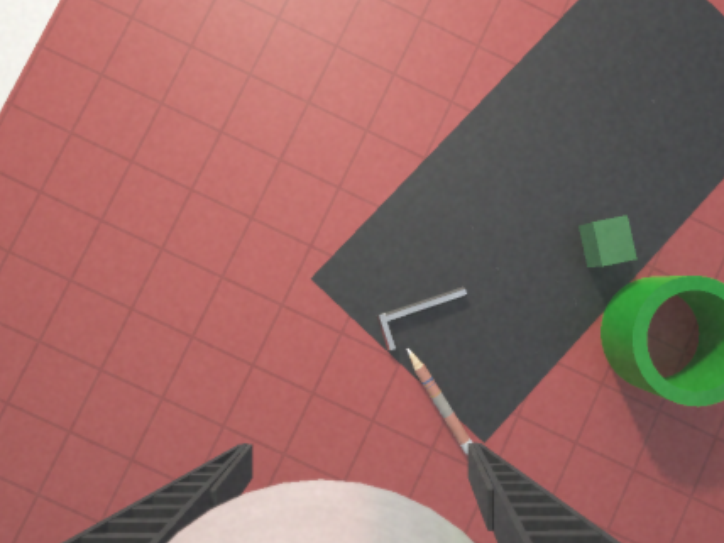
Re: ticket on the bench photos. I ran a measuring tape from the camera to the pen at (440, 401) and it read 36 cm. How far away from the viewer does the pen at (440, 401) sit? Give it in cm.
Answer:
36 cm, as you mentioned.
